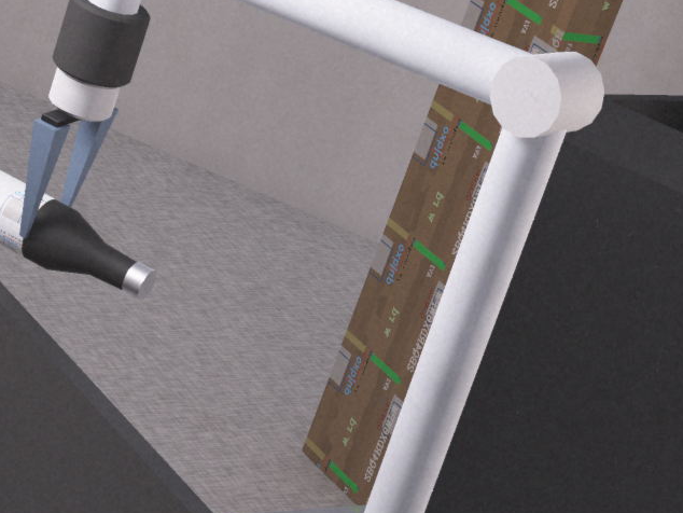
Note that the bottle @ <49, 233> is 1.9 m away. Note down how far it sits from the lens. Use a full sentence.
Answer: The distance from the camera to the bottle @ <49, 233> is 1.9 m.
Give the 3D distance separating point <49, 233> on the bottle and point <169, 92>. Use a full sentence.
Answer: A string stretched from point <49, 233> on the bottle to point <169, 92> would measure 3.33 m.
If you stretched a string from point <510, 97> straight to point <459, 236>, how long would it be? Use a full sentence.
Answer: A string stretched from point <510, 97> to point <459, 236> would measure 2.14 m.
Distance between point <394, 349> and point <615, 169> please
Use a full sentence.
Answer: Going straight from point <394, 349> to point <615, 169> covers 1.87 m.
